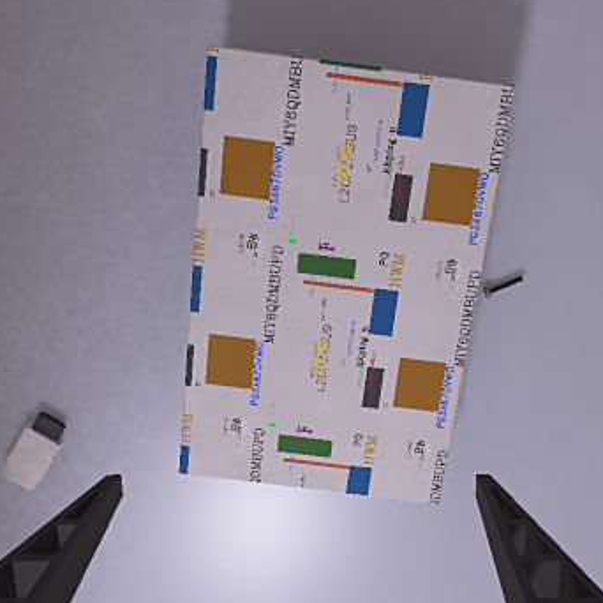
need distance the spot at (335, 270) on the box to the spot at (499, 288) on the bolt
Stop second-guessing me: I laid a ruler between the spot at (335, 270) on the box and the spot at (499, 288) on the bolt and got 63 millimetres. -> 63 millimetres
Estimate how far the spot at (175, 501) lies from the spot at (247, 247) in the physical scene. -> 113 millimetres
